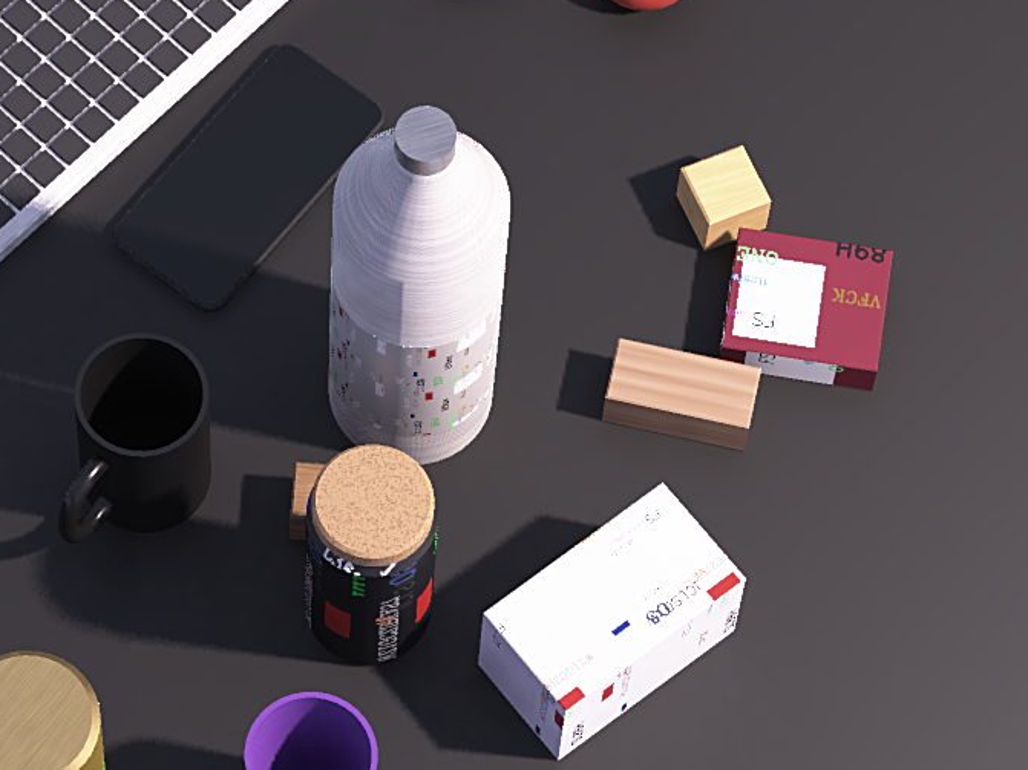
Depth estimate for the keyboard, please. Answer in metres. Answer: about 2.86 m
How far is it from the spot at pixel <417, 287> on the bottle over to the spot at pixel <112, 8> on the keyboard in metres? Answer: about 0.38 m
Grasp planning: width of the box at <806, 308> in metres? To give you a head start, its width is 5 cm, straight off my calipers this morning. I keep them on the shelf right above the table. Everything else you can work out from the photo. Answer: 0.05 m
